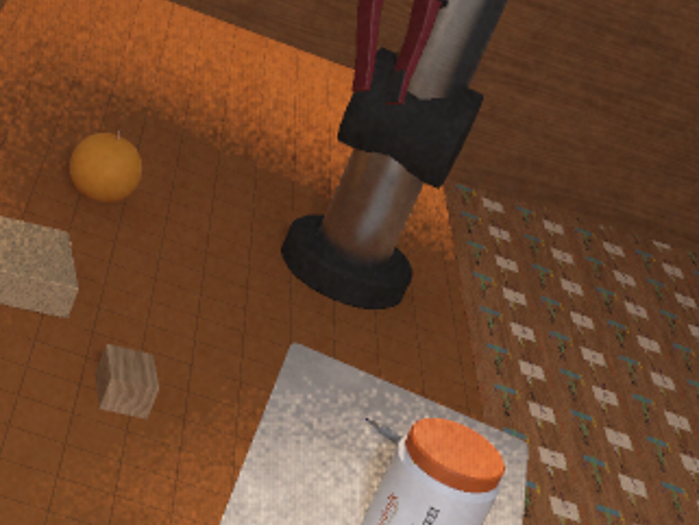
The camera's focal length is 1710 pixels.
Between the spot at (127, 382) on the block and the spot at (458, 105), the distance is 0.49 m.
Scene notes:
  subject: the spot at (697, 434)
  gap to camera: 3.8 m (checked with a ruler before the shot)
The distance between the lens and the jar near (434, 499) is 1.45 m.
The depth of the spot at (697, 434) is 3.8 m.
